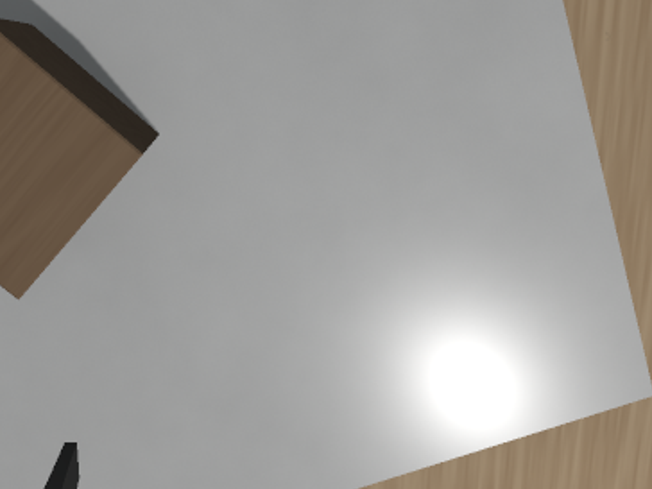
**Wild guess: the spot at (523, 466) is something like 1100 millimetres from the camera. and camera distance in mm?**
319 millimetres

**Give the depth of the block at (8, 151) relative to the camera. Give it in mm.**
201 millimetres

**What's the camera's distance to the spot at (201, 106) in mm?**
263 millimetres

